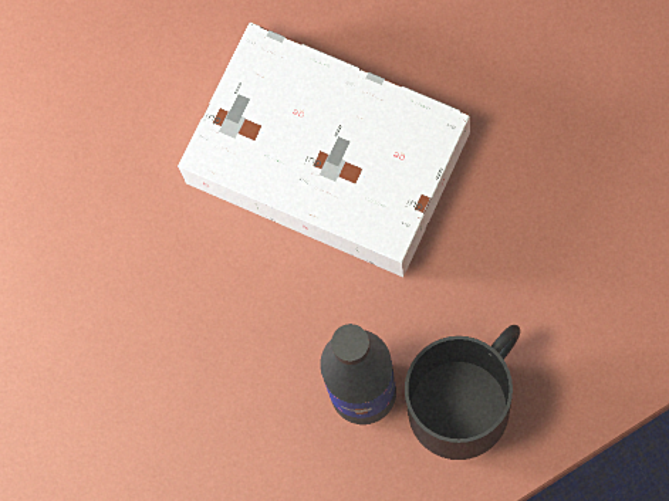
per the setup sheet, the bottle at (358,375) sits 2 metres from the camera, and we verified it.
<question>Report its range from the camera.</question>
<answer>Depth: 2 metres.</answer>
